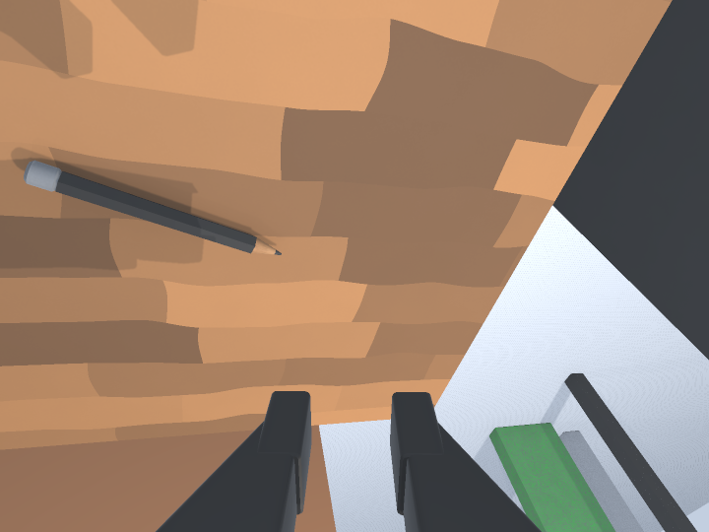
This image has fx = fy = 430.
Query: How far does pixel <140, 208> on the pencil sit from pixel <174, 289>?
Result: 4.6 cm
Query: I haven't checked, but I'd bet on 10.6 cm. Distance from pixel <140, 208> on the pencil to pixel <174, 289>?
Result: 4.6 cm
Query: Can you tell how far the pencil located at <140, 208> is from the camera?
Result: 15.1 cm
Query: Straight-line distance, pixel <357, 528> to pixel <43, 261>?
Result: 281.5 cm
